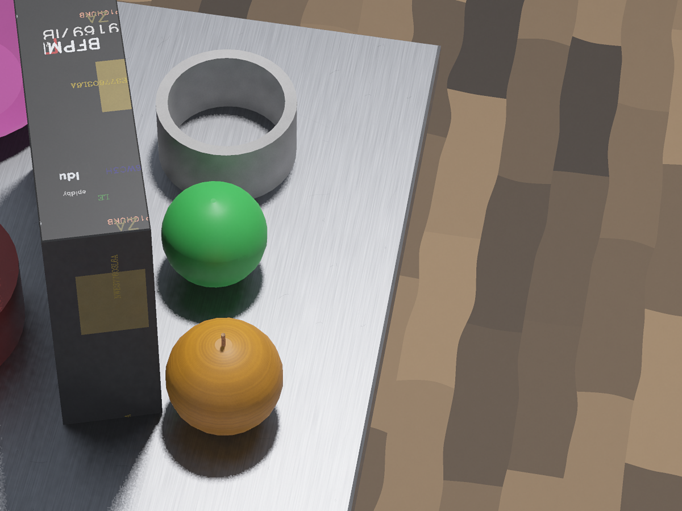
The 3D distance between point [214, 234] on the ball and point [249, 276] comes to 0.06 m.
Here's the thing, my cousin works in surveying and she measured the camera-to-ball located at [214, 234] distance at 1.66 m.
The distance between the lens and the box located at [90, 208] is 1.5 m.
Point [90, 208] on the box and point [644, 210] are 1.23 m apart.
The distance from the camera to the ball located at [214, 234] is 1.66 m.
